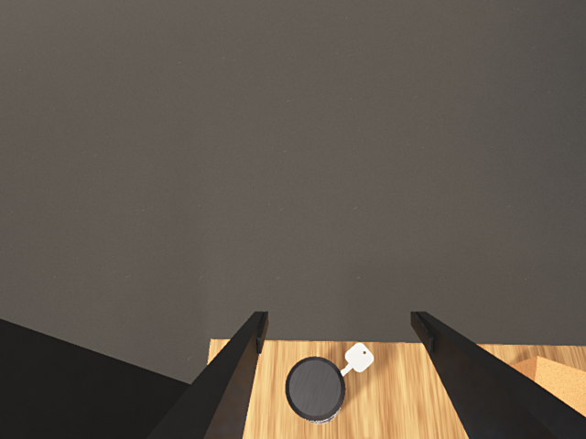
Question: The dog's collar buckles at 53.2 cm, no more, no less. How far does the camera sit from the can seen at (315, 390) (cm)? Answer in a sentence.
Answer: The range from the camera to the can seen at (315, 390) is 34.9 cm.

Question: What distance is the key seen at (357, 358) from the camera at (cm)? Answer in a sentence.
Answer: Measured from the camera, the key seen at (357, 358) is 48.2 cm away.

